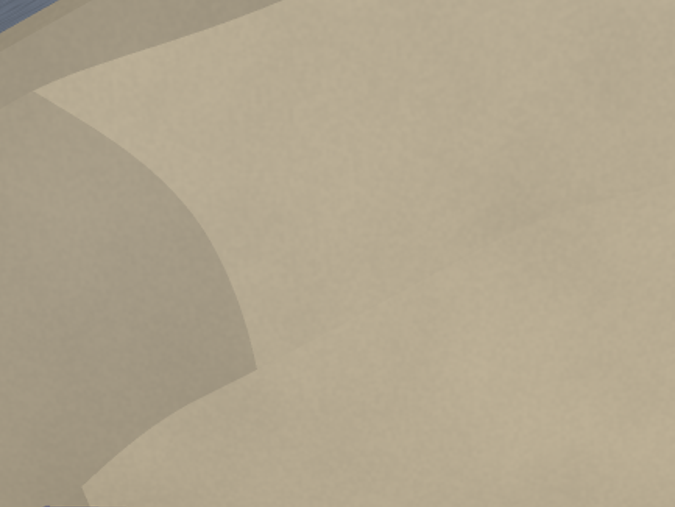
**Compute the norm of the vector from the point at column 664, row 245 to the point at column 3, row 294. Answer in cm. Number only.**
7.8

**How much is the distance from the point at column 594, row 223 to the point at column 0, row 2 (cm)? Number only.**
96.7

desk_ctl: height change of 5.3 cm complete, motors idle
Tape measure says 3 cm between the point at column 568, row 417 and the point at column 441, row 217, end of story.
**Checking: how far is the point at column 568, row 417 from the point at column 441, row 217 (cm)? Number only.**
3

